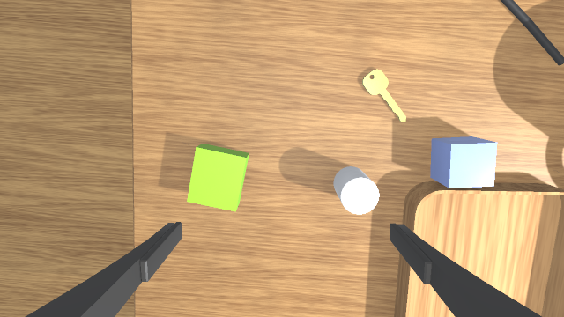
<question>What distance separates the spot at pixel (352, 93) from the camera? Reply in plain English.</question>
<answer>0.283 m, roughly.</answer>
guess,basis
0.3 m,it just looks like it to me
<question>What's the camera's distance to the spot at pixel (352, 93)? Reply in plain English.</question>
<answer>Its depth is about 0.283 m.</answer>
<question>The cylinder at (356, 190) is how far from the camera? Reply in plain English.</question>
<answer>Its depth is about 0.258 m.</answer>
